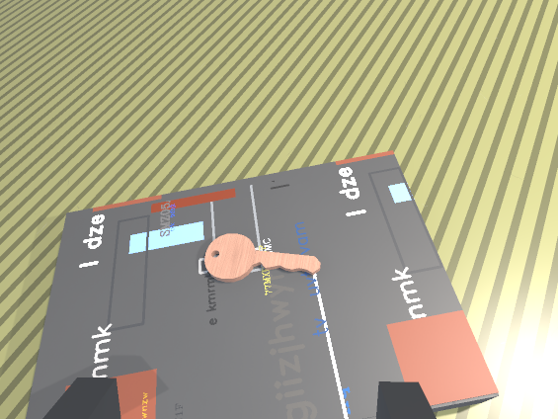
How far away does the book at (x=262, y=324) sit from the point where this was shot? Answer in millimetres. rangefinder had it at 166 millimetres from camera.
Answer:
166 millimetres.
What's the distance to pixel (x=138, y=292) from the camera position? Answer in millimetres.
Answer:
Approx. 182 millimetres.
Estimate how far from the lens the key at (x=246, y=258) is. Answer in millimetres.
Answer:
Approx. 181 millimetres.
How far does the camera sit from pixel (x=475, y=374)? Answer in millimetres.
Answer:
Approx. 145 millimetres.
